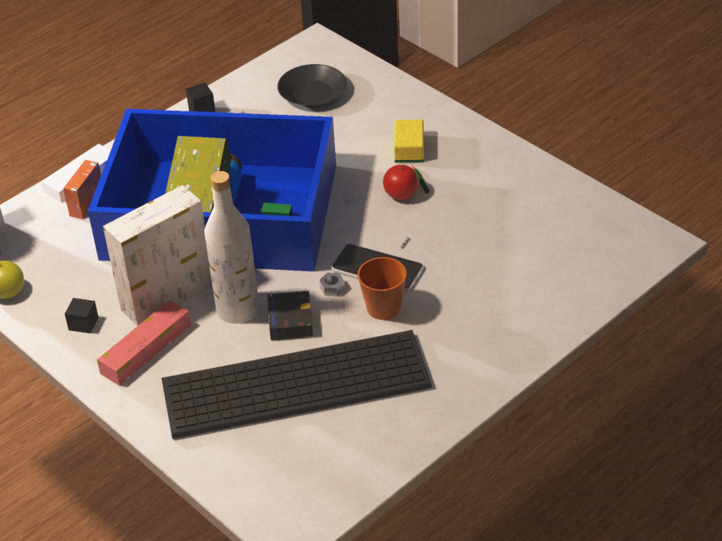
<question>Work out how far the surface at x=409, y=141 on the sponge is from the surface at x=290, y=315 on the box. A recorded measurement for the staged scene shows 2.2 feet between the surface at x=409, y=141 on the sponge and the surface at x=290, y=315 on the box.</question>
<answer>According to the information above, 2.2 feet.</answer>
